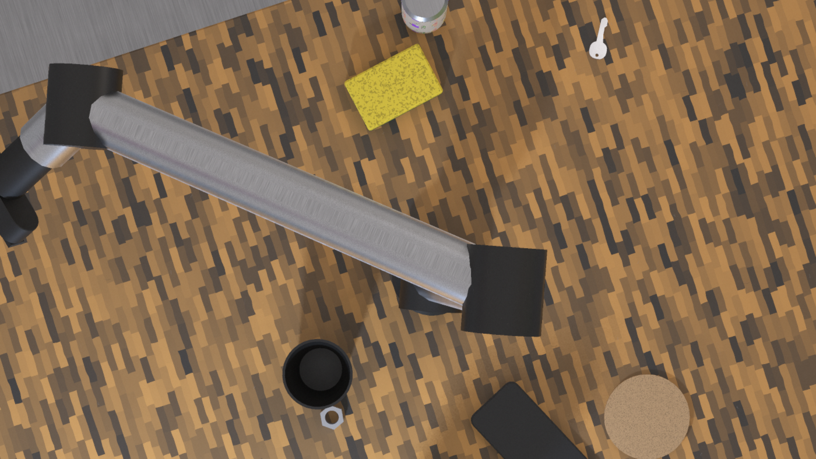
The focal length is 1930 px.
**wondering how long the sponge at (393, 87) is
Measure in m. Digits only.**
0.1

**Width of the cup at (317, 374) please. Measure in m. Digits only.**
0.08

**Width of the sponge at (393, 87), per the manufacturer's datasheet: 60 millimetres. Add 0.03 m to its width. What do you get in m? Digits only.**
0.09

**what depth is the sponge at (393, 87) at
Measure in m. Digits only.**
2.07

